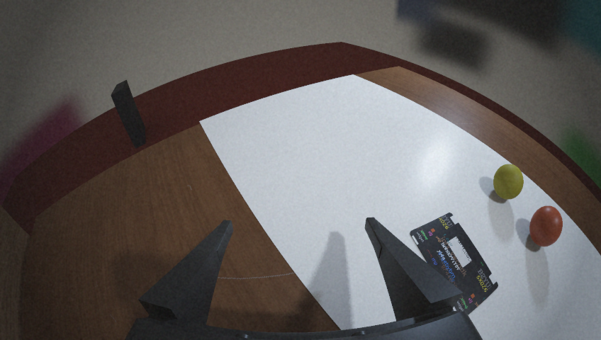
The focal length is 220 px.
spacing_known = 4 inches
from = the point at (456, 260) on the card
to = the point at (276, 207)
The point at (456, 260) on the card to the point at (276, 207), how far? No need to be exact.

4 inches

